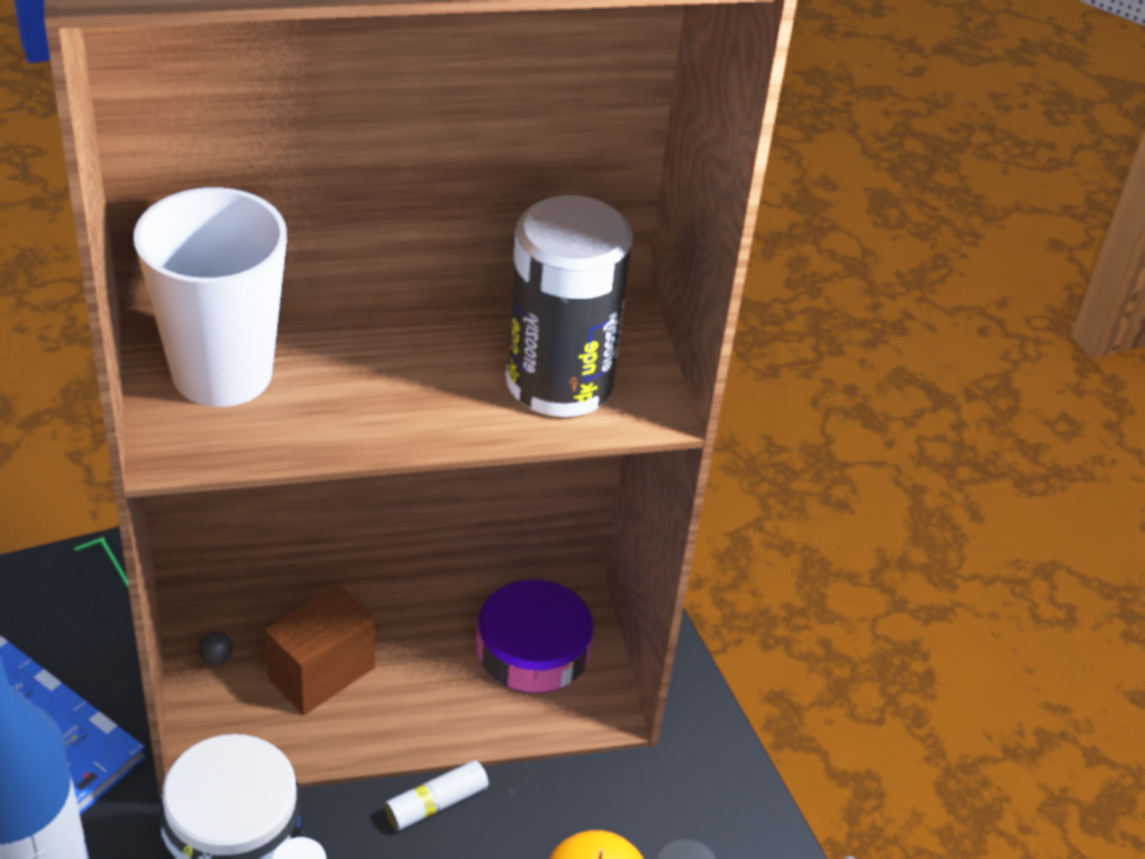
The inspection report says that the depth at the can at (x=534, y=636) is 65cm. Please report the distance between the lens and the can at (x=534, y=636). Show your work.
Depth = 65.0 cm (given)
No estimate is needed, so the answer is 65.0 cm.
